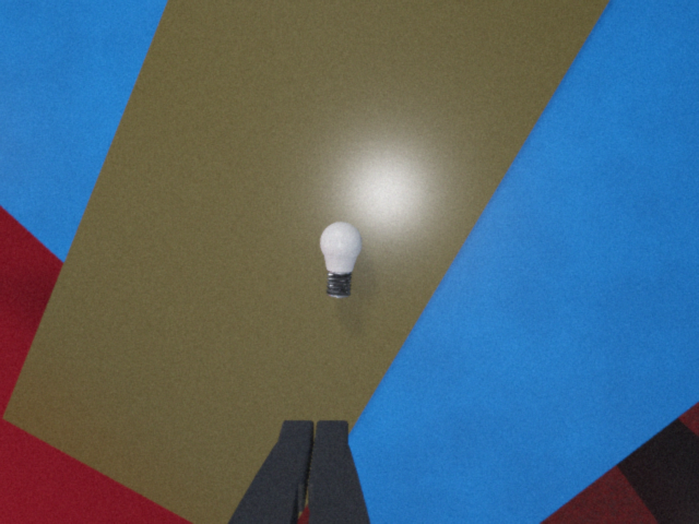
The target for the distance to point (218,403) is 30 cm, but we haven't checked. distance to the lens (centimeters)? About 35.6 centimetres
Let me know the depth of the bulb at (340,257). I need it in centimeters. About 29.9 centimetres
